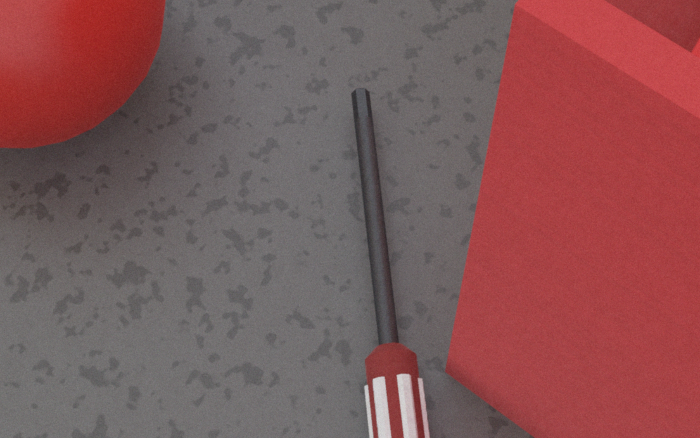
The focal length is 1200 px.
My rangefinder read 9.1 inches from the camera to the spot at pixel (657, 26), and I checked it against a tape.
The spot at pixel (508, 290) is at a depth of 10 inches.
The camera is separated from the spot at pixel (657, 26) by 9.1 inches.
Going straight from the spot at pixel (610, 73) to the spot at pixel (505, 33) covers 8.1 inches.
